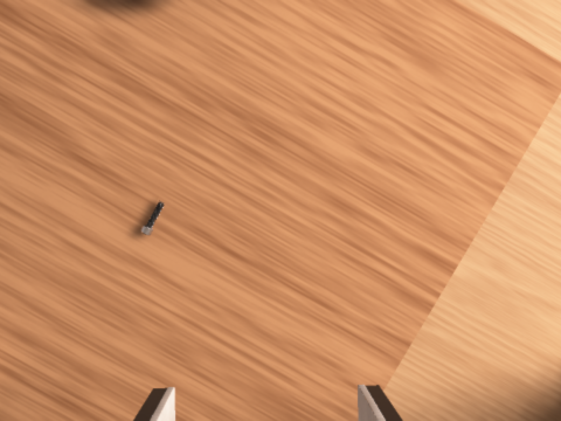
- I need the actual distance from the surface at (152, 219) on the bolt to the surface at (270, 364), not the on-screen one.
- 108mm
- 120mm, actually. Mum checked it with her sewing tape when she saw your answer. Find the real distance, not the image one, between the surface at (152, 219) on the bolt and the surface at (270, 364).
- 120mm
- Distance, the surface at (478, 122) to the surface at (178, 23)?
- 200mm
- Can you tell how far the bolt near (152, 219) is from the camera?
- 253mm
